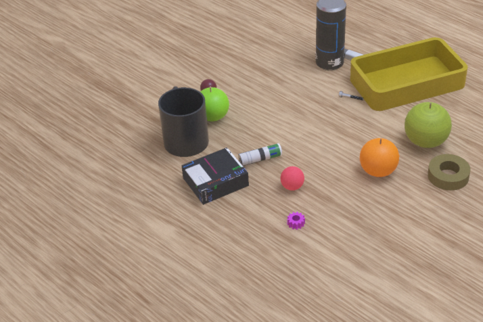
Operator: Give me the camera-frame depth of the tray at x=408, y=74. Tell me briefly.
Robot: Roughly 1.62 metres from the viewpoint.
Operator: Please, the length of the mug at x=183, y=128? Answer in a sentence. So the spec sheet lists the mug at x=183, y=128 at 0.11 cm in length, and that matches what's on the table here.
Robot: It looks closer to 0.11 metres, so I'd double-check that 0.11 cm.
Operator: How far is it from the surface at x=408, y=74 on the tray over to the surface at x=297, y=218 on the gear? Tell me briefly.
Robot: I get 0.42 metres.
